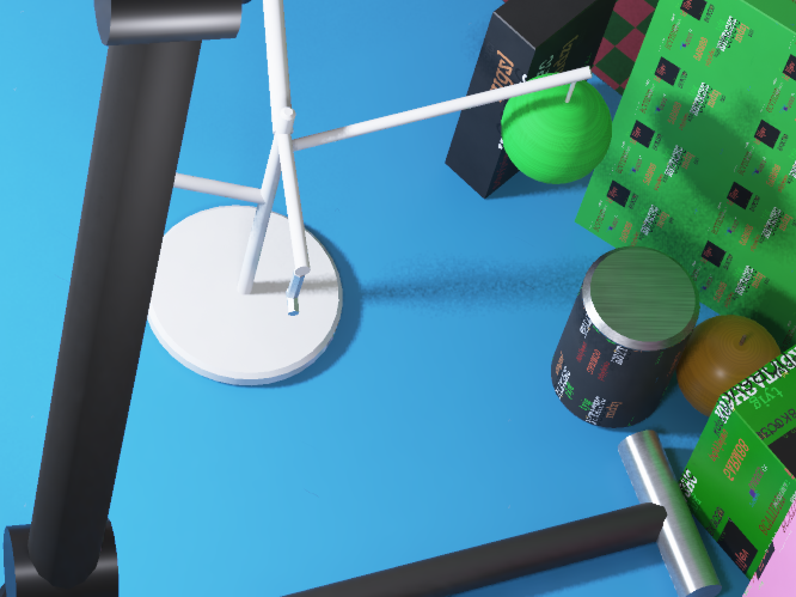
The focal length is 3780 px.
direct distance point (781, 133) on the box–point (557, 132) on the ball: 14 cm
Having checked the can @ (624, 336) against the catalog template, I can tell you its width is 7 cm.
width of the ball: 6 cm
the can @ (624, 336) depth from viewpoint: 225 cm
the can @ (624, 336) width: 7 cm
